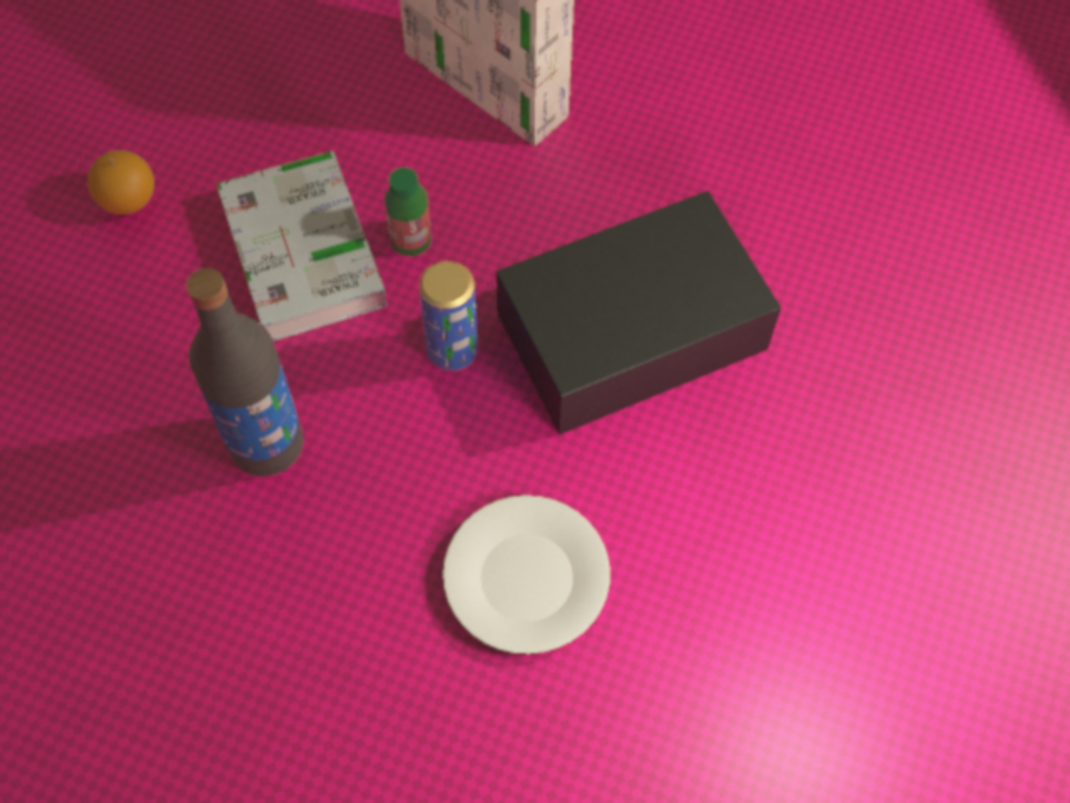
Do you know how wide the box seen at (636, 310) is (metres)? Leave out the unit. 0.17
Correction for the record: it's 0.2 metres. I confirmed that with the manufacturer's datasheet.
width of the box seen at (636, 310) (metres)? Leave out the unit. 0.2
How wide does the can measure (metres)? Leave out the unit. 0.06
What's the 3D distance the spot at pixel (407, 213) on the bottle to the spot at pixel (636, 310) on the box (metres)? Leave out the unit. 0.3
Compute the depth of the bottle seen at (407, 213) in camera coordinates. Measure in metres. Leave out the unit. 1.64
